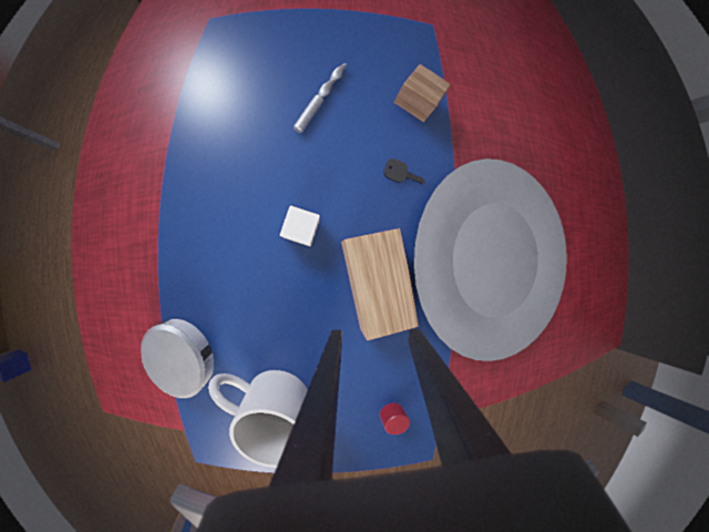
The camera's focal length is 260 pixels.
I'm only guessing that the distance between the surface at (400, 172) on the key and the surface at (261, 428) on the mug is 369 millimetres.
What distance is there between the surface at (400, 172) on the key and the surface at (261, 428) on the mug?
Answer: 318 millimetres
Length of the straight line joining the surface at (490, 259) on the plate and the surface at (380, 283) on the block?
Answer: 151 millimetres
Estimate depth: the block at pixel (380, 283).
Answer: 235 millimetres
